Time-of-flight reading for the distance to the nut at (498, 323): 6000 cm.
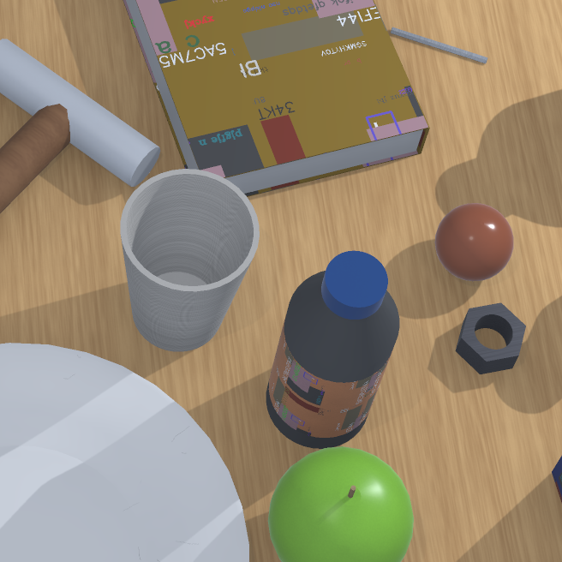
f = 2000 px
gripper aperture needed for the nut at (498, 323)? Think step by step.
6000 cm can't be right, so I'll go by the picture.
Distance from the camera: about 107.3 cm
Opposite edges: (461, 331), (520, 345)
Size in pixels = sqrt((520 - 461)^2 + (345 - 331)^2) = 61 px
Real size = distance from the camera * size in pixels / focal length = 107.3 * 61 / 2000 = 3.3 cm
